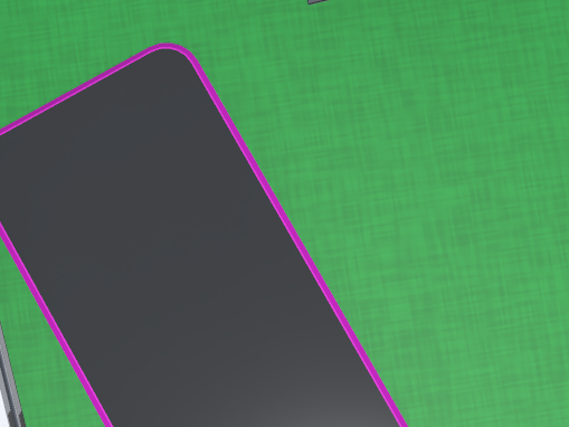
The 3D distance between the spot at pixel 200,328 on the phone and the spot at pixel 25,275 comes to 0.05 m.
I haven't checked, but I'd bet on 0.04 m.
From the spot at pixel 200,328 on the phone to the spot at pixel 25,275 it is 0.05 m.
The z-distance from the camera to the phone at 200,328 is 0.38 m.
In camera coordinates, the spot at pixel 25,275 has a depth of 0.38 m.
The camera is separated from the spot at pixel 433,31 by 0.4 m.
